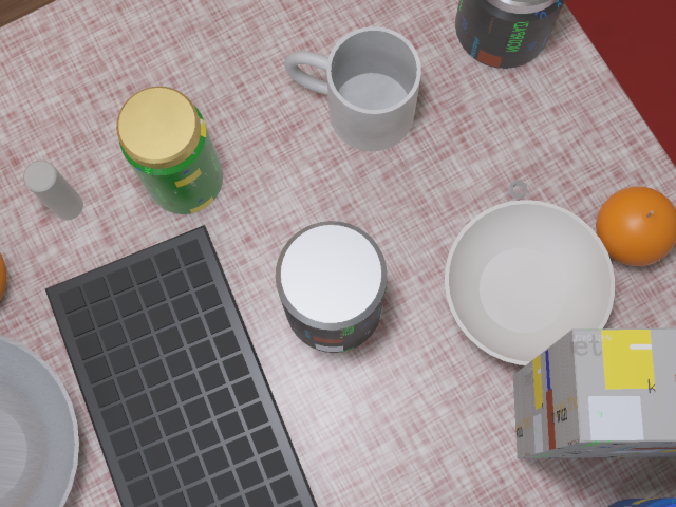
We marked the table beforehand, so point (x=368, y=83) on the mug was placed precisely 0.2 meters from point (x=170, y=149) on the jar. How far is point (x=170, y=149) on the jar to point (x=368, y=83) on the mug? 0.2 meters
